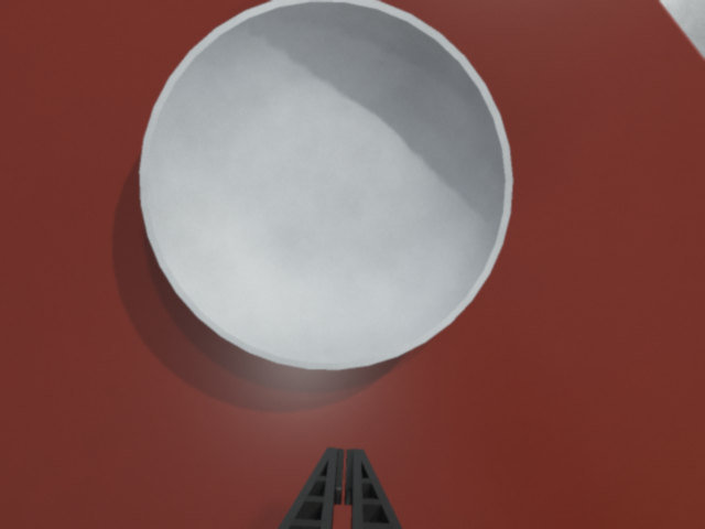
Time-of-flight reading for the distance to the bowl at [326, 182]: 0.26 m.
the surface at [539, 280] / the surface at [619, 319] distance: 0.044 m
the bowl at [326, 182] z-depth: 0.26 m
